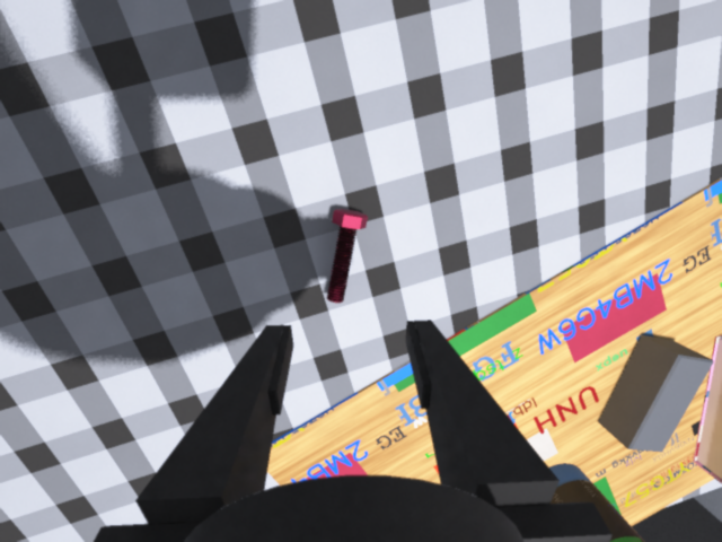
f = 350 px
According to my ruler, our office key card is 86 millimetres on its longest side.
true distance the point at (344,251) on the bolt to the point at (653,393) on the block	221 millimetres
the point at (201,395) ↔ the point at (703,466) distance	390 millimetres
